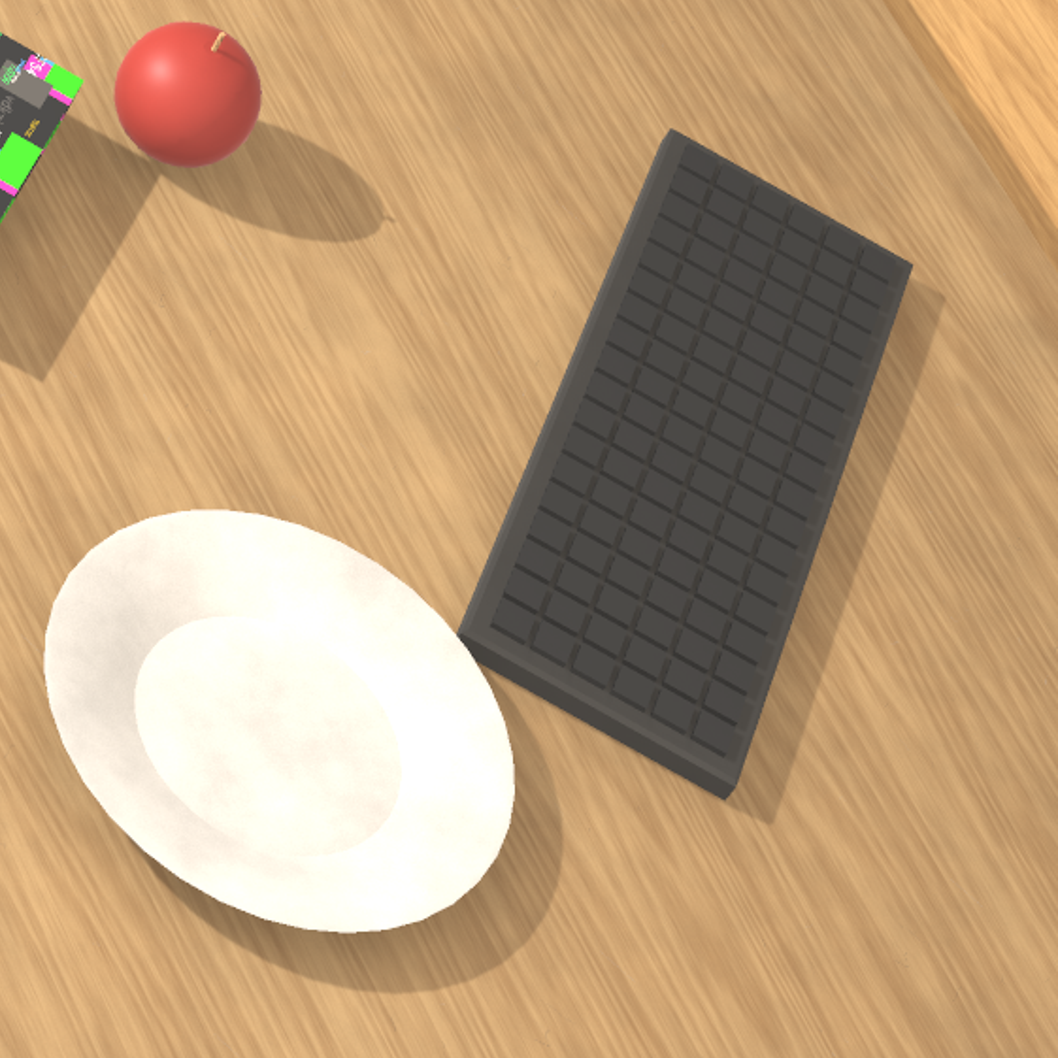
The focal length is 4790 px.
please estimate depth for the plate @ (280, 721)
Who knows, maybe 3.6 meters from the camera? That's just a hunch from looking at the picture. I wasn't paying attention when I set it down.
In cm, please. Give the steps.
Actual size ≈ 20.1 cm
Endpoints: (75, 568), (483, 874)
Size in the image = √((483 - 75)² + (874 - 568)²) = 510 px
Distance = focal length · actual size / size in the image = 4790 · 20.1 / 510 = 188.8 cm
